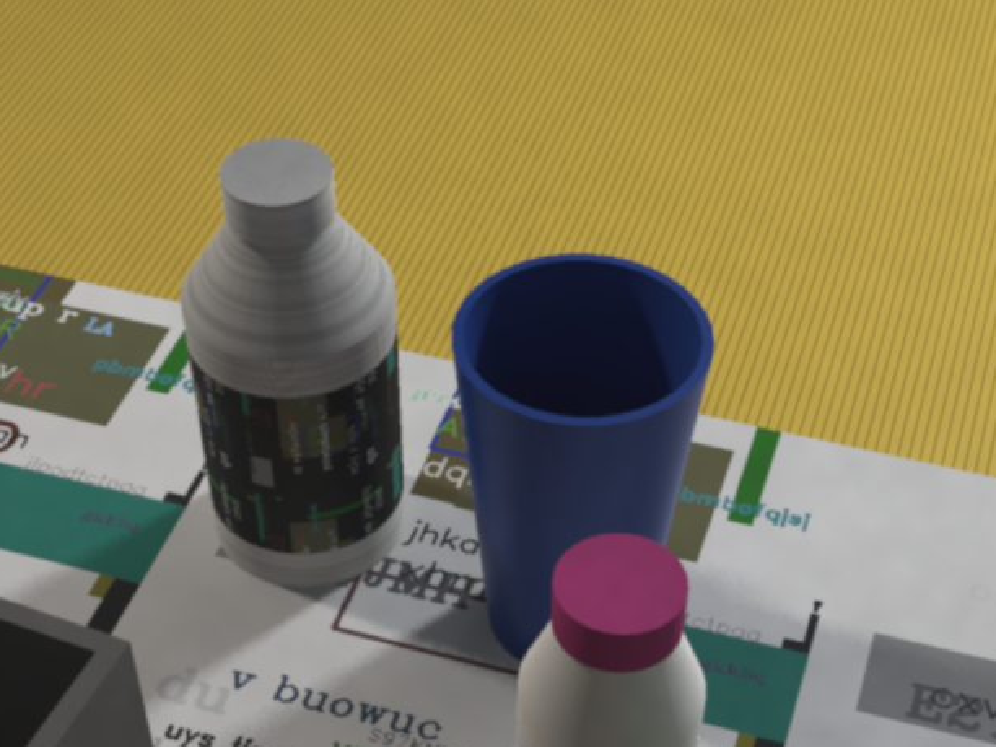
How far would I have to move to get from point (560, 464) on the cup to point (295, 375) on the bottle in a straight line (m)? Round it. Roughly 0.08 meters in a straight line.
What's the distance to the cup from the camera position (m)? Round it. 0.46 meters.
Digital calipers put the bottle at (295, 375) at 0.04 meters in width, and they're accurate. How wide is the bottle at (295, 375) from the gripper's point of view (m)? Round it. 0.04 meters
